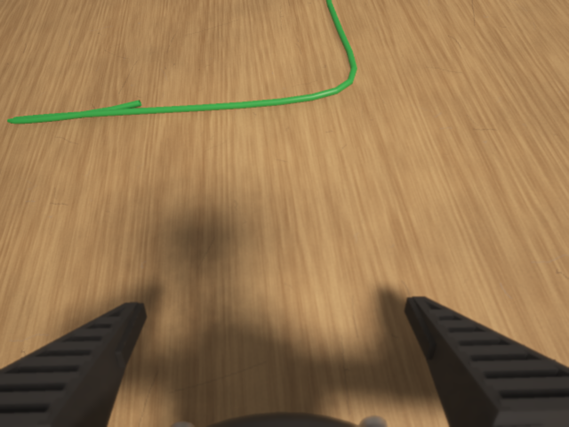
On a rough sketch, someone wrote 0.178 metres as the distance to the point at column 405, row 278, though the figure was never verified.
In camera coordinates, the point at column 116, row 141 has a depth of 0.199 metres.
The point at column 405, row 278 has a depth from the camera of 0.141 metres.
